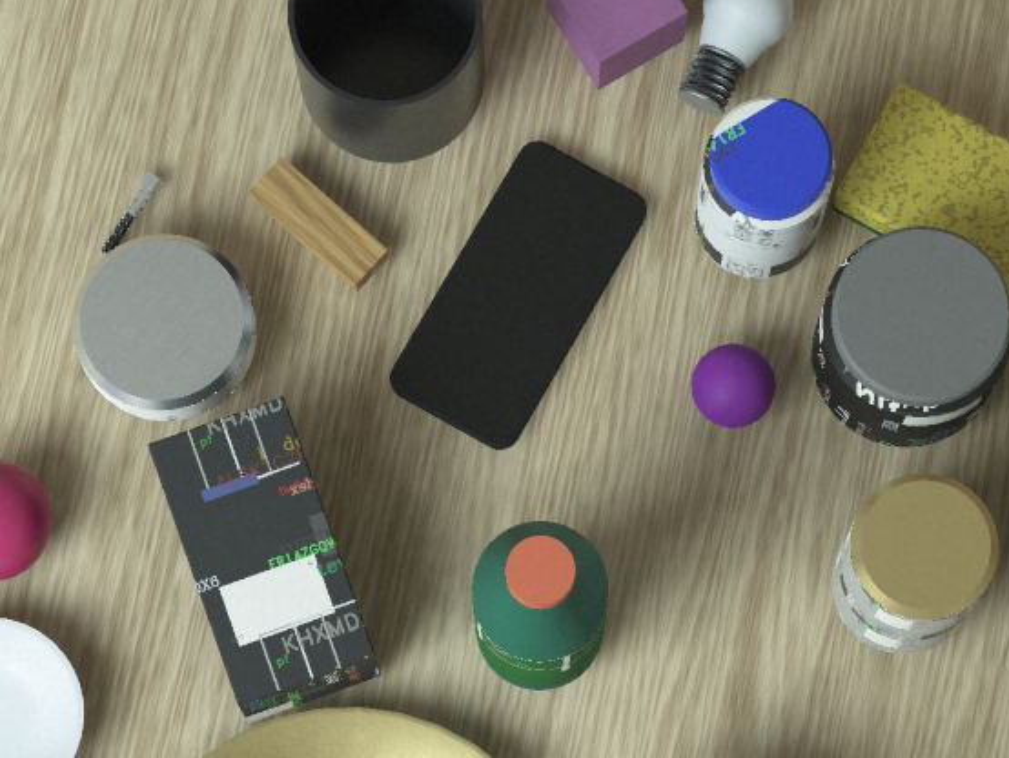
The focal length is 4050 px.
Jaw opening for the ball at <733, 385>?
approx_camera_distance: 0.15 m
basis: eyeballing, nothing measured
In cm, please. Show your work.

Distance from the camera: about 190.2 cm
Edge pixels: (703, 356), (761, 414)
Apparent size = sqrt((761 - 703)^2 + (414 - 356)^2) = 82 px
Actual size = distance from the camera * apparent size / focal length = 190.2 * 82 / 4050 = 3.9 cm
